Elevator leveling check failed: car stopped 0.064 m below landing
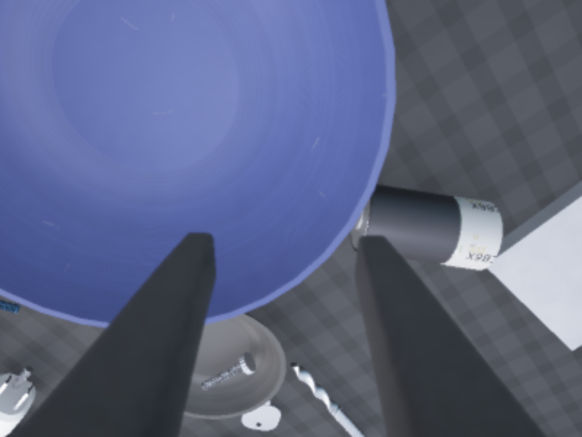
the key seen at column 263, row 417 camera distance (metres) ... 0.299
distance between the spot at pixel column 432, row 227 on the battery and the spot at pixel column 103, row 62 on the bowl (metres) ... 0.159
